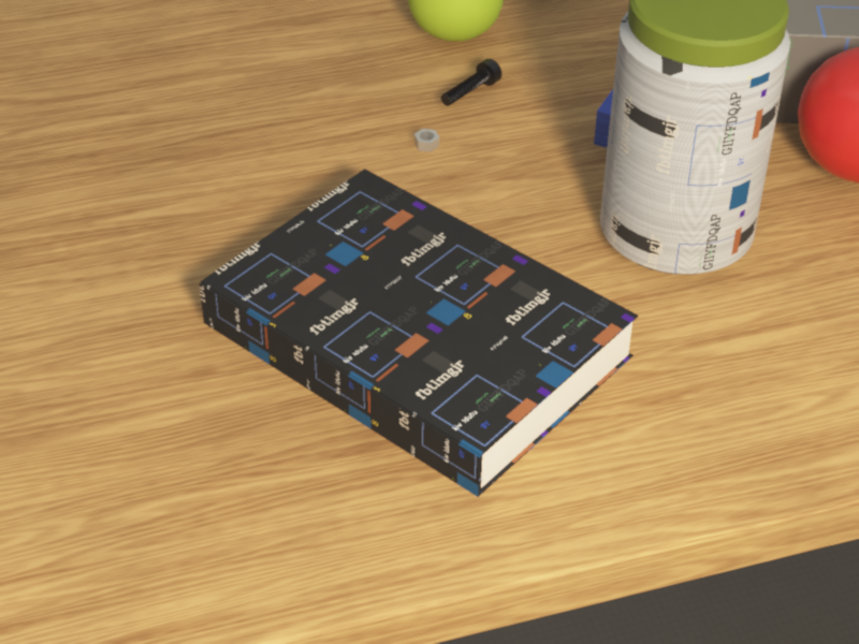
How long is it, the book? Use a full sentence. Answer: The overall length of the book works out to 0.181 m.
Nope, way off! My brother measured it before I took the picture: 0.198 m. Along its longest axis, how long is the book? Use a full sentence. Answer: The longest visible dimension of the book is 0.198 m.
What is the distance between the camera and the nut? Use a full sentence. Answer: Relative to the camera, the nut sits at a depth of 1.035 m.
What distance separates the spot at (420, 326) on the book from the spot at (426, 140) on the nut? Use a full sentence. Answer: Measured in 3D, the distance from the spot at (420, 326) on the book to the spot at (426, 140) on the nut is 0.209 m.
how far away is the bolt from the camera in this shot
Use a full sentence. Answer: The bolt has a depth from the camera of 1.069 m.
